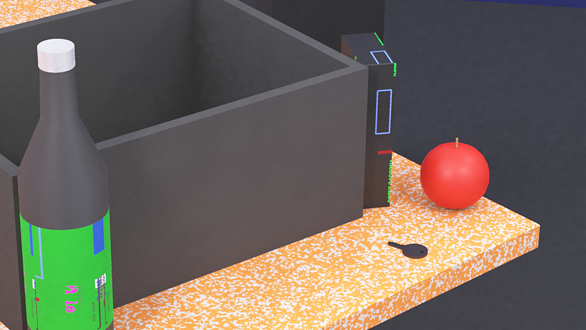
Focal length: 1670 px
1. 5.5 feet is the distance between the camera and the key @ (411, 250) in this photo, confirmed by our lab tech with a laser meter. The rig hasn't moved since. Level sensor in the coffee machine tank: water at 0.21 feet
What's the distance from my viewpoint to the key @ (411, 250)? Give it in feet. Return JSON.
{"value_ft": 5.5}
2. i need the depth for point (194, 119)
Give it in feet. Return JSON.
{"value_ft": 5.1}
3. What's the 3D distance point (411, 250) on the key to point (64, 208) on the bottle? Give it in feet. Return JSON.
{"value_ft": 1.4}
